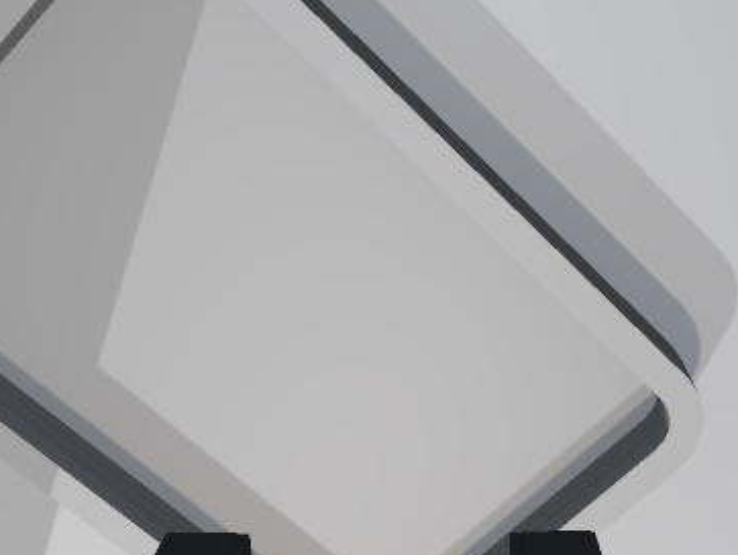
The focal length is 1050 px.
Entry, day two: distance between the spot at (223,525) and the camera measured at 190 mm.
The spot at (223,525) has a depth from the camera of 190 mm.
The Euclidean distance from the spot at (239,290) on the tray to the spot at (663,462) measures 75 mm.
